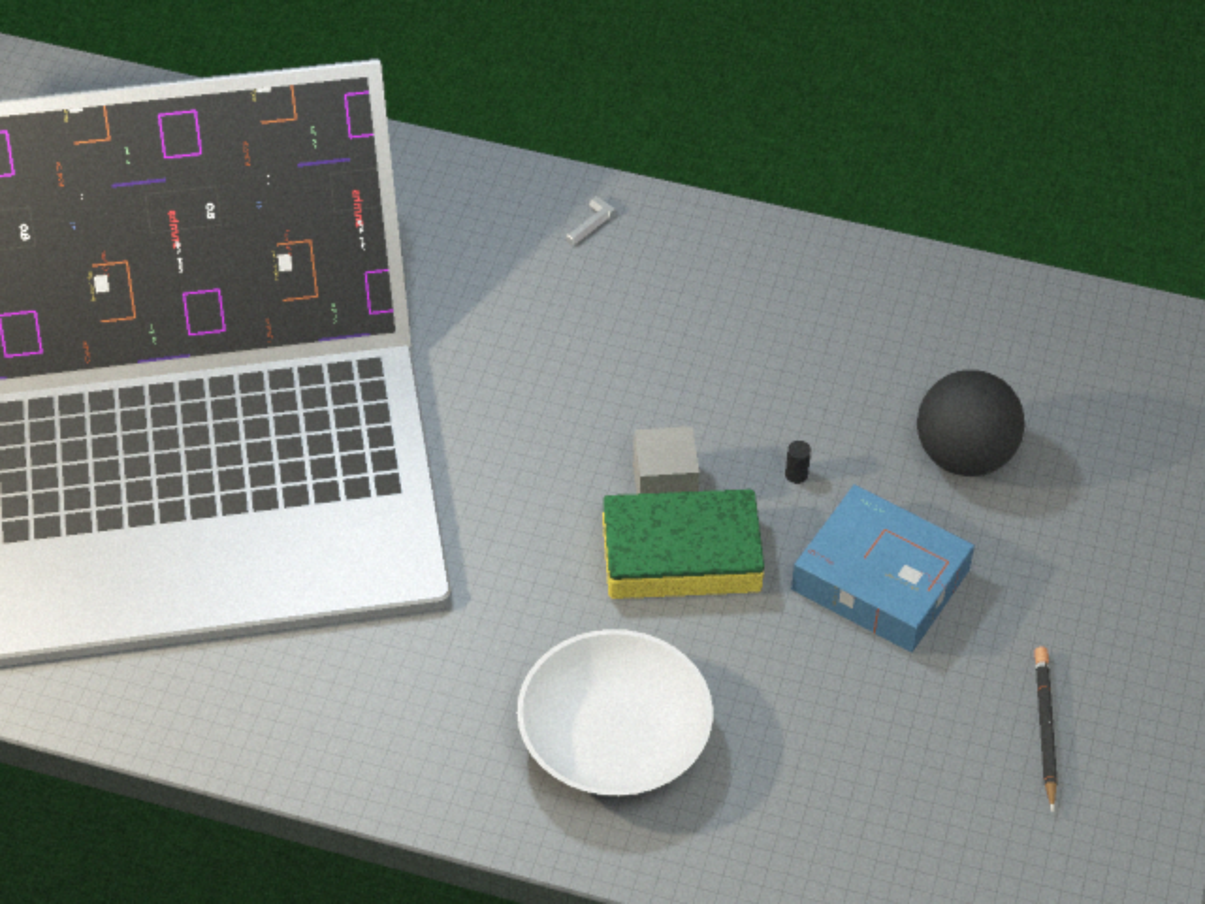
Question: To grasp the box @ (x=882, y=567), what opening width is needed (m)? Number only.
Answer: 0.09

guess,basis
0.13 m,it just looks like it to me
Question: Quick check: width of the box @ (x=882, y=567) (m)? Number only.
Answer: 0.09

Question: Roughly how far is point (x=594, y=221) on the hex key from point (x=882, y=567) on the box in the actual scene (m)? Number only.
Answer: 0.35

